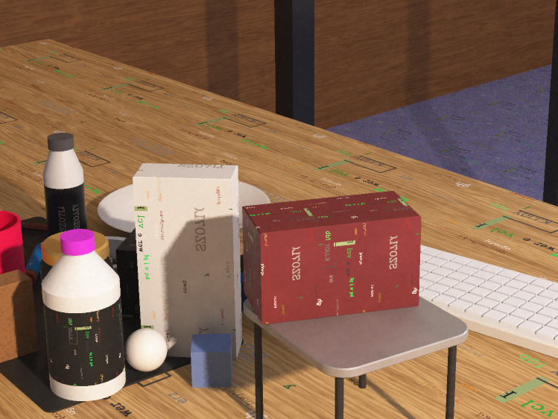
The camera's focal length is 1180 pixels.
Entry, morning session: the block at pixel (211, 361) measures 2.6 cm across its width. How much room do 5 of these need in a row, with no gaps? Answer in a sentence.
Going by the figure you gave, it's 13 cm.
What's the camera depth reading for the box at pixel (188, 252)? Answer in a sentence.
The camera is 79.5 cm from the box at pixel (188, 252).
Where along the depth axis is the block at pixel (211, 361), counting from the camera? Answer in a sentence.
That's 77.9 cm.
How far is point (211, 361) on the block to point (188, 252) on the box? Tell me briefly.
Straight line: 7.4 cm.
